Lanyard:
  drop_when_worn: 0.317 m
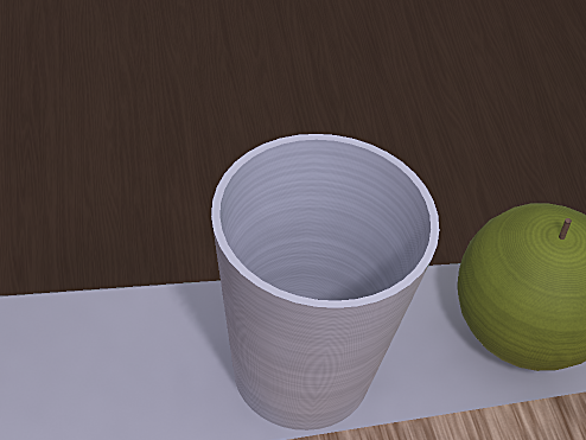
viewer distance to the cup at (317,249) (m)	0.493
